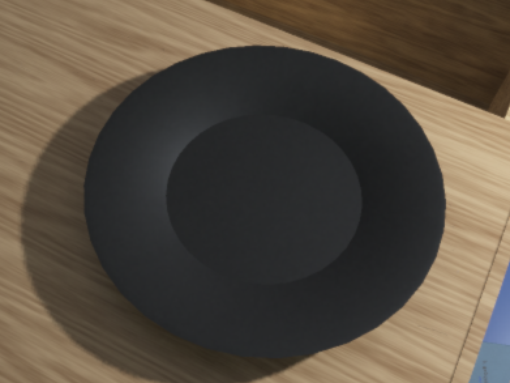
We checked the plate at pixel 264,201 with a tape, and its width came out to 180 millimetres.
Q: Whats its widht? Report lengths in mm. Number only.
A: 180
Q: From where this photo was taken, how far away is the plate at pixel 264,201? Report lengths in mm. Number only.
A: 338
